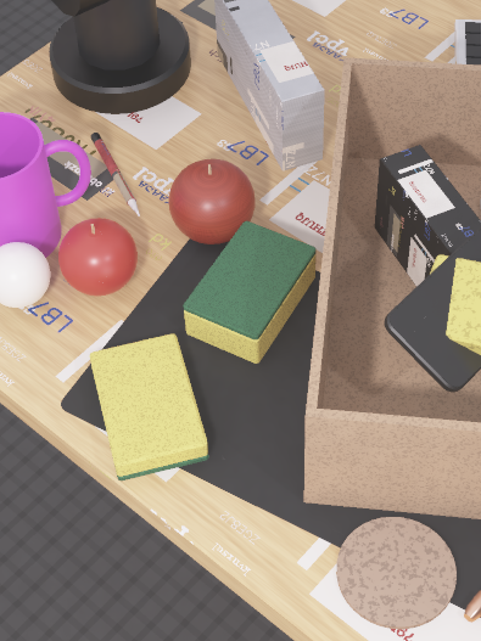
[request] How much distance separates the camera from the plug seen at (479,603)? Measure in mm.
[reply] 896 millimetres
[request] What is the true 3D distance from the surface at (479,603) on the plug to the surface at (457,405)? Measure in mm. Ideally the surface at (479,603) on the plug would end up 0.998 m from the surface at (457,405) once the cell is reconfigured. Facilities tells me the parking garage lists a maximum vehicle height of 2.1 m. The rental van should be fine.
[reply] 174 millimetres
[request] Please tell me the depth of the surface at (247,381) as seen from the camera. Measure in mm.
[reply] 1034 millimetres
